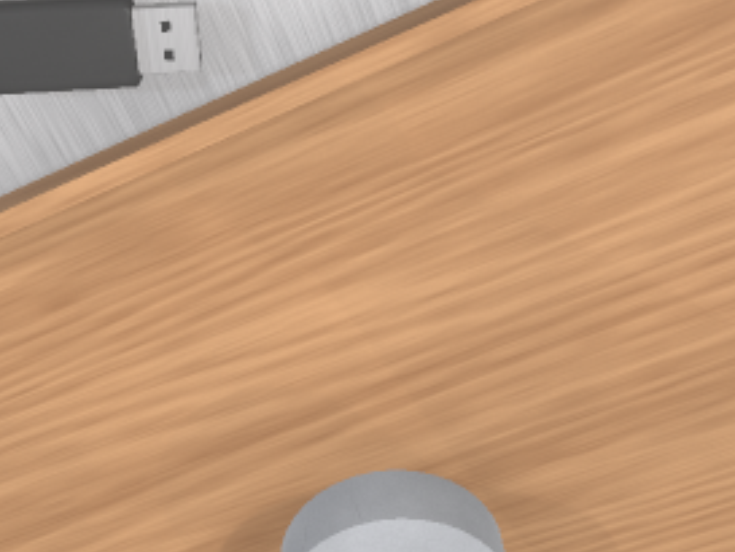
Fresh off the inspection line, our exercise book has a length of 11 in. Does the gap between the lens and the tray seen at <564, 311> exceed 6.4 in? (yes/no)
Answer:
yes
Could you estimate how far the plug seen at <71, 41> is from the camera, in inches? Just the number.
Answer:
8
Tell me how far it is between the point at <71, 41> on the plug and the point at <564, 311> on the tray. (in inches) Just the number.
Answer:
4.6
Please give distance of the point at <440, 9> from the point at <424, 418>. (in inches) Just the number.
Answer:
3.7
